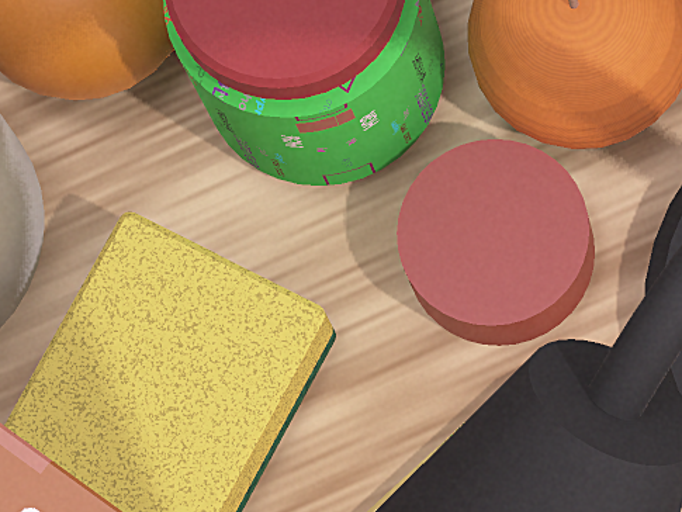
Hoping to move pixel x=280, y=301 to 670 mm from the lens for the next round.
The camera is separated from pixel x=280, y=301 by 1170 mm.
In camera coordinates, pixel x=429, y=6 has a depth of 1166 mm.
